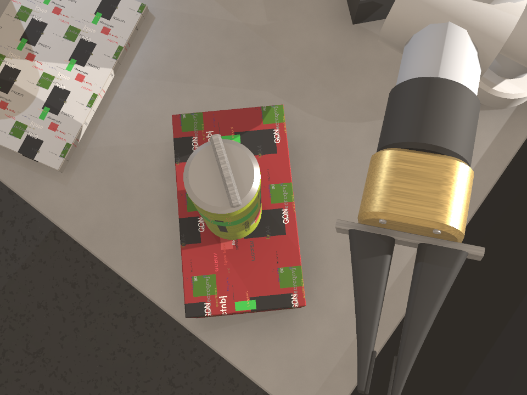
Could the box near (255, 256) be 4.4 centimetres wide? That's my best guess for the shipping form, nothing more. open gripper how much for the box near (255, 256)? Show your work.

Depth ≈ 51.0 cm
Edges: (178, 217), (294, 206)
Apparent span = √((294 − 178)² + (217 − 206)²) = 117 px
Focal length ≈ 560 px
True span = depth × apparent span ÷ focal length = 51.0 × 117 ÷ 560 = 10.7 cm
